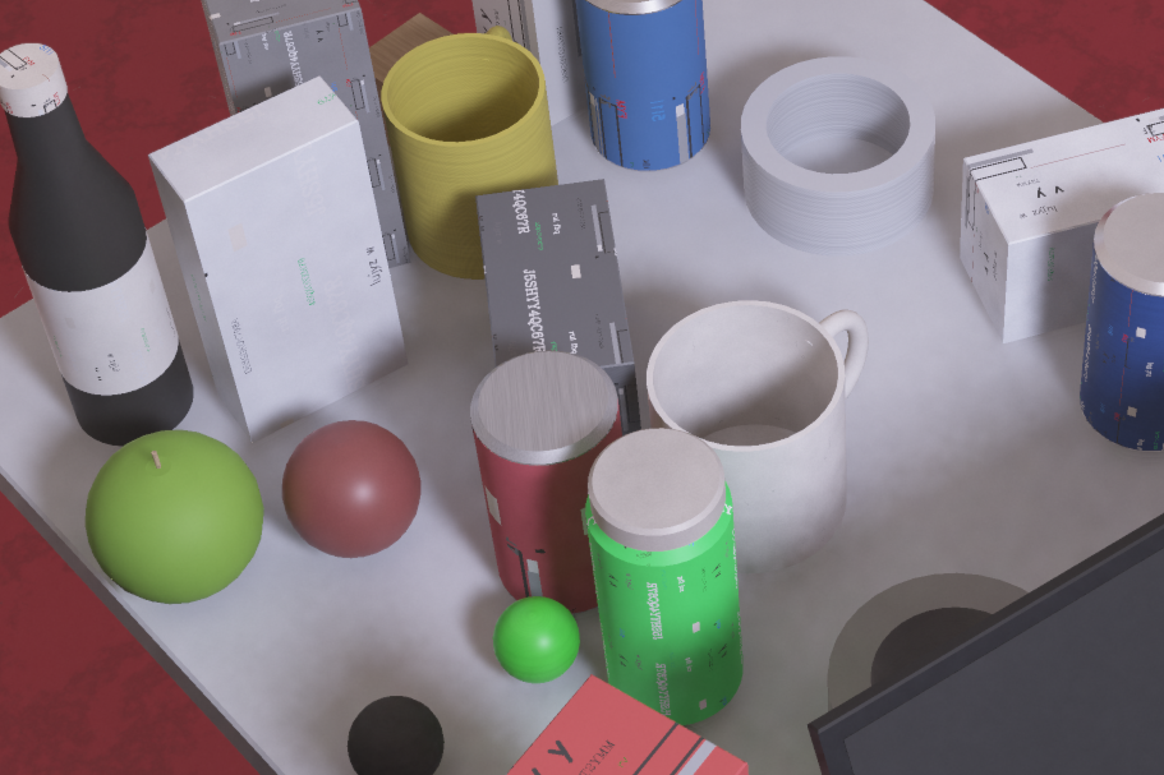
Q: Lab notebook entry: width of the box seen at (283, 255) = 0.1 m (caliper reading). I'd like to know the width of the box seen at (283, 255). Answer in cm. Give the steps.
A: True size = 10.0 cm (given)
Answer: 10.0 cm
